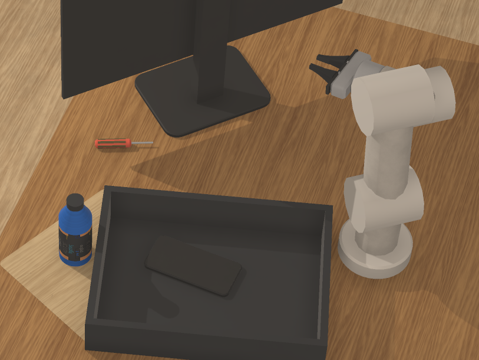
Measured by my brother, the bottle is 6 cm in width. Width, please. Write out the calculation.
Physical span = 6.0 cm, as given
Answer: 6.0 cm
